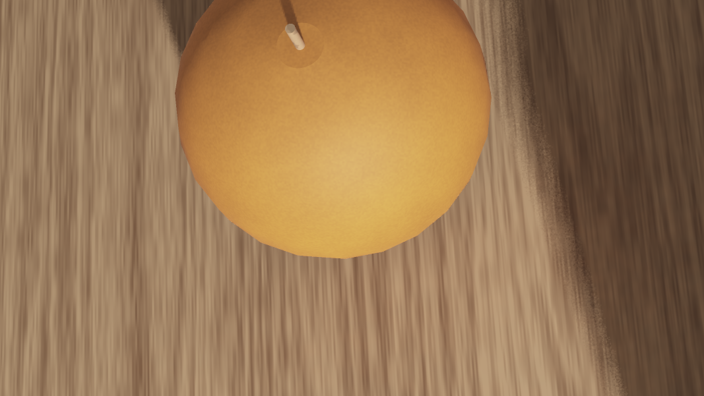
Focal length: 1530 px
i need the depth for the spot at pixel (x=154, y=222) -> 45.2 centimetres
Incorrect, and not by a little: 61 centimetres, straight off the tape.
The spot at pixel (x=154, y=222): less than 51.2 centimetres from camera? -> no
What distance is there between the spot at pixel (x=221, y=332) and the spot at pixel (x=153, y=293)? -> 3.3 centimetres
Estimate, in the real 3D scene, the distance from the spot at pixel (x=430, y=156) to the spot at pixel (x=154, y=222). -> 14.5 centimetres
